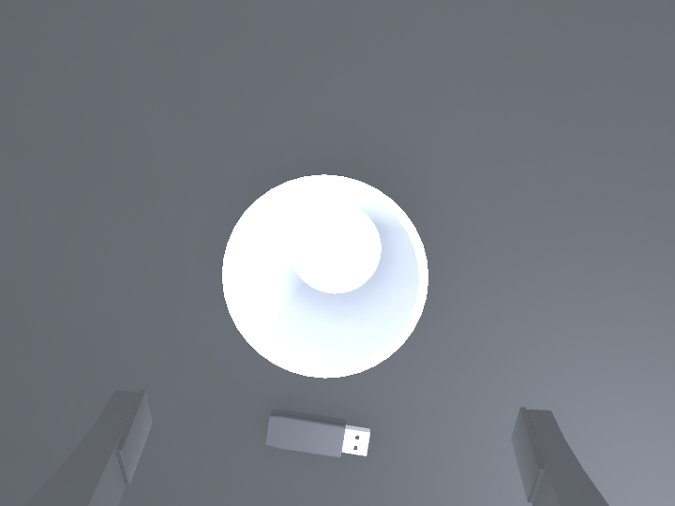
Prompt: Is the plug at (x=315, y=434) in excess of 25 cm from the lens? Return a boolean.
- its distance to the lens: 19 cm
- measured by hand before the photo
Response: False

